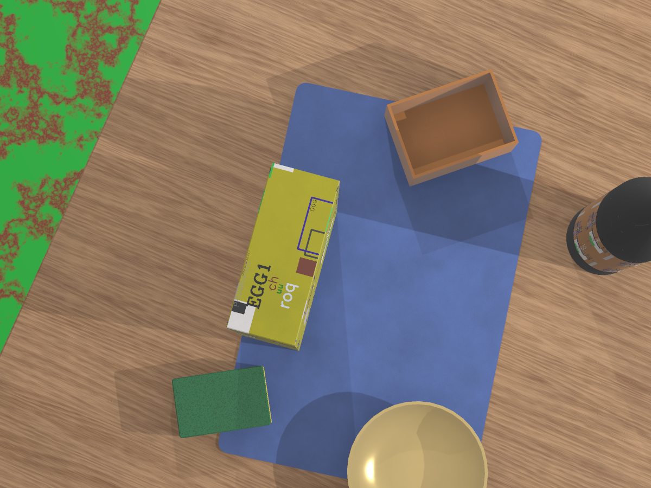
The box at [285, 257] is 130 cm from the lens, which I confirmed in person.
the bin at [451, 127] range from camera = 157 cm
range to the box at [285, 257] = 130 cm
